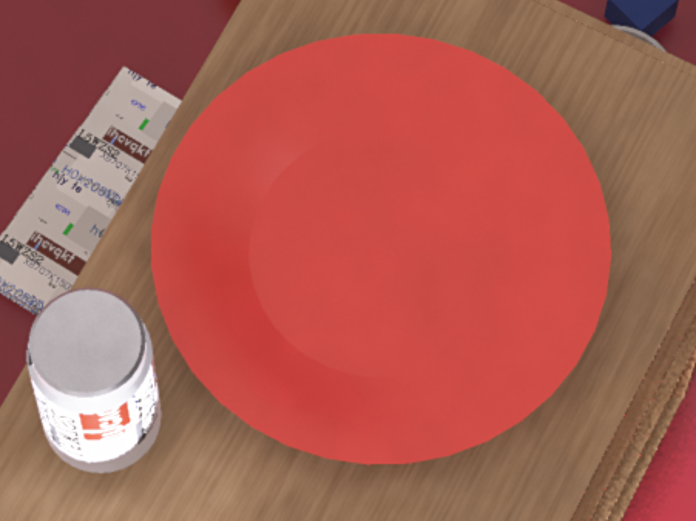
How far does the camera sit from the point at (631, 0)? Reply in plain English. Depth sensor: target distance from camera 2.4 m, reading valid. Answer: The distance between the lens and the point at (631, 0) is 2.4 m.
